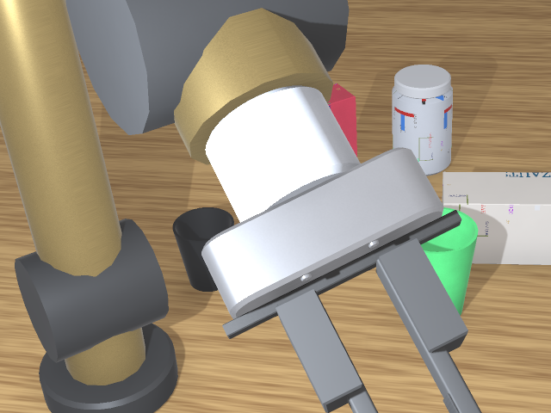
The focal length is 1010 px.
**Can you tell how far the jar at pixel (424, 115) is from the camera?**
Approximately 124 centimeters.

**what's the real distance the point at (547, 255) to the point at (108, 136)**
Approximately 65.1 centimeters.

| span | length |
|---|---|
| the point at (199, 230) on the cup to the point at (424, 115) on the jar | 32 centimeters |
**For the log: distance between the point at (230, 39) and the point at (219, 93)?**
Approximately 2.7 centimeters.

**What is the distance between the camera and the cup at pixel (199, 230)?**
Approximately 114.4 centimeters.

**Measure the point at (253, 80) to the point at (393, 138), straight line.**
Approximately 85.2 centimeters.

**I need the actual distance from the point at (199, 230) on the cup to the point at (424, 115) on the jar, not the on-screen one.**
32 centimeters.

